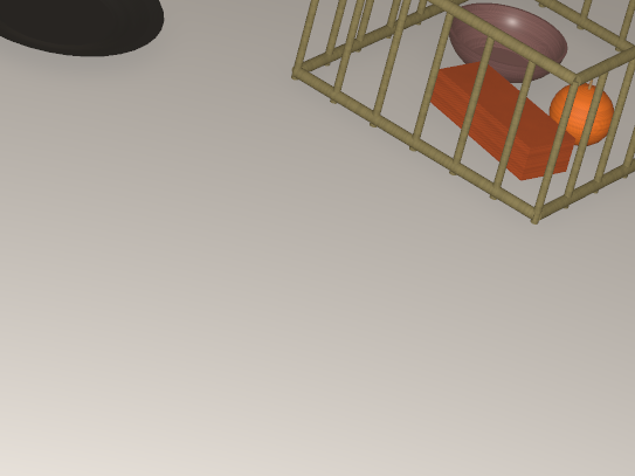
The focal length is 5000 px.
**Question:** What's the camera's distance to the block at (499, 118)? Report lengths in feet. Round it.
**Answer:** 15 feet

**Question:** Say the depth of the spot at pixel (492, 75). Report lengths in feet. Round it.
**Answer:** 15 feet

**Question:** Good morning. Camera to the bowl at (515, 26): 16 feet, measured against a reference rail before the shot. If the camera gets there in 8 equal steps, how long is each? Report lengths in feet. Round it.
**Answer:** 2 feet

